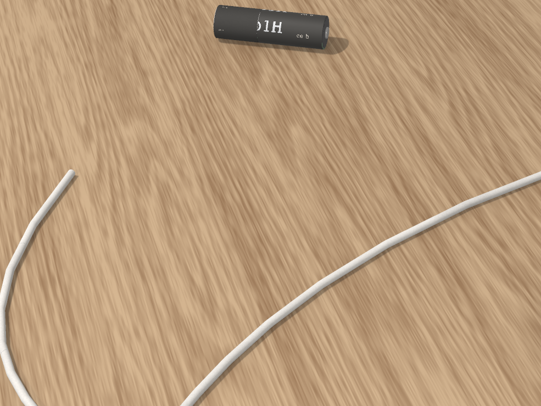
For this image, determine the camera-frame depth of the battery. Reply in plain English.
The camera is 31.3 inches from the battery.

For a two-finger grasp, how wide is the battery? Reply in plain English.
Maybe 0.8 inches.

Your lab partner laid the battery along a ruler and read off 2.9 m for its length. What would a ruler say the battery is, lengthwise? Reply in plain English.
Roughly 2.9 inches. The 2.9 m figure must have the wrong number or unit.

